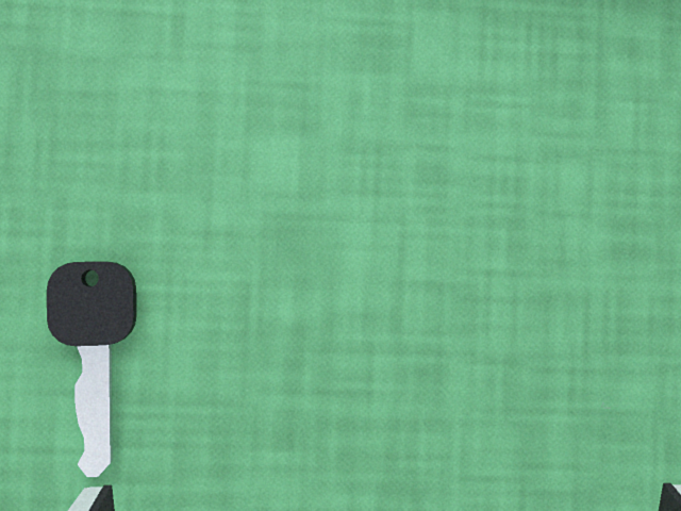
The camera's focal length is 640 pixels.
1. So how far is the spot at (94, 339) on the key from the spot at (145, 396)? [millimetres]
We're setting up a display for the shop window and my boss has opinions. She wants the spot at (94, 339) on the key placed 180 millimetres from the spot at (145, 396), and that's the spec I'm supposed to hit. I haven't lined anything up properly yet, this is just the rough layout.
Around 18 millimetres, point to point.
